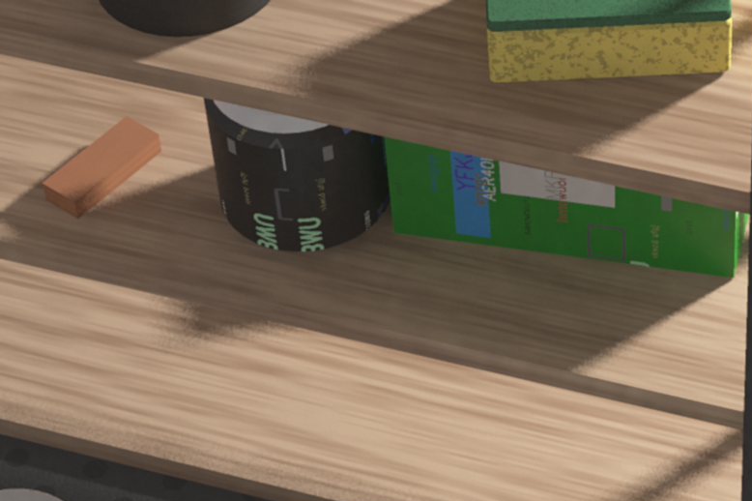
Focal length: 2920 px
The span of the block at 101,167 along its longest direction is 0.06 m.
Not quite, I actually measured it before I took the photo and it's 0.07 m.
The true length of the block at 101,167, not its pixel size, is 0.07 m.
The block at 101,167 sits 1.61 m from the camera.
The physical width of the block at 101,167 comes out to 0.03 m.
